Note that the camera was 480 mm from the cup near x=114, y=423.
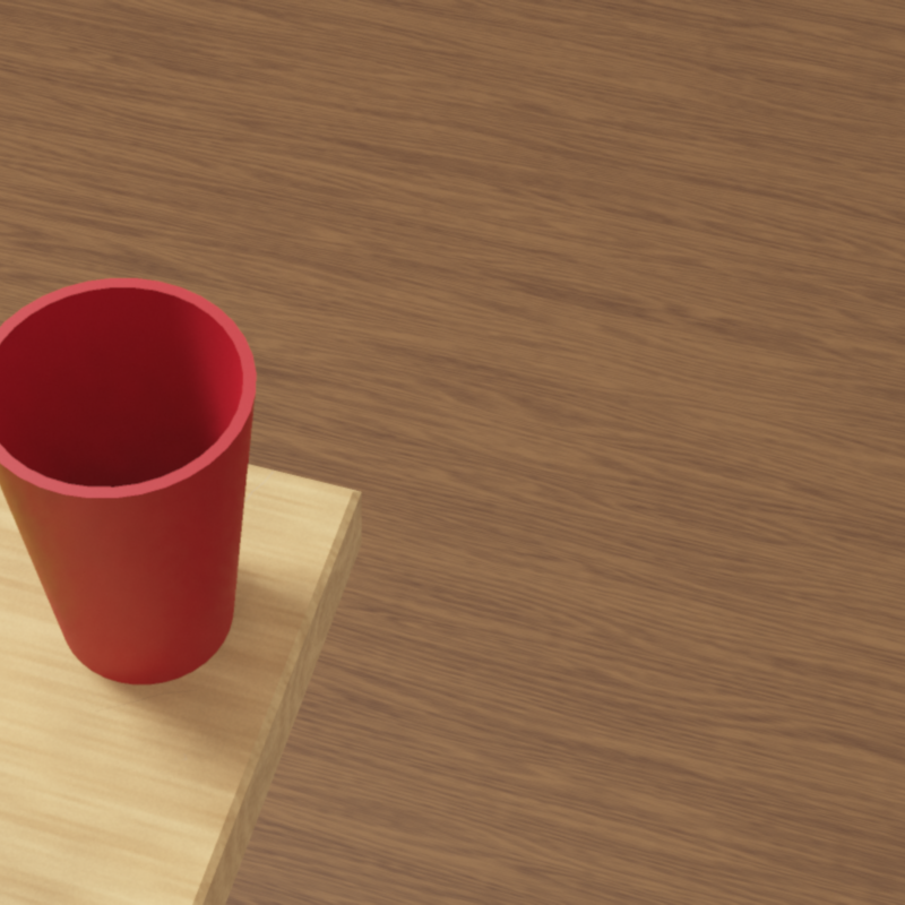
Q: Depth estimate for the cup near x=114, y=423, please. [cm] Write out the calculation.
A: Depth ≈ 48.0 cm, as given
Answer: 48.0 cm
